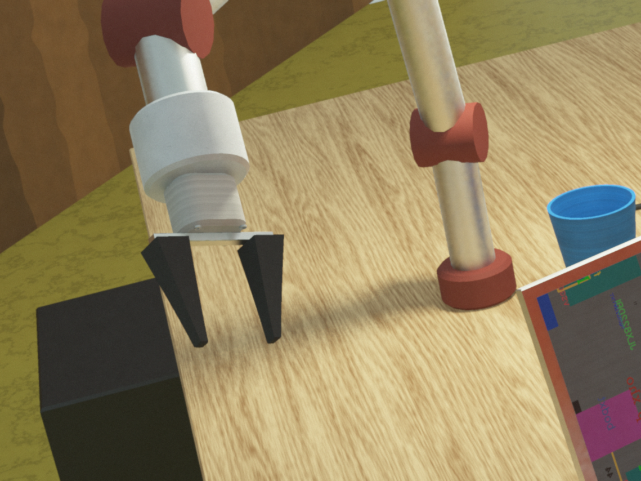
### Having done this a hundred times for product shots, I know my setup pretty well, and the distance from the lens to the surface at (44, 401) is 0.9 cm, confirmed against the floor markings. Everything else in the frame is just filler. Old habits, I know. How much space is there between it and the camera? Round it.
It looks closer to 240 cm, so I'd double-check that 0.9 cm.

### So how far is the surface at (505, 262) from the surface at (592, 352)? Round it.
47 cm

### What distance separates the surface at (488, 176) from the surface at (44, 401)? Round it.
75 cm

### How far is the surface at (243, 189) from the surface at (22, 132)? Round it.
252 cm

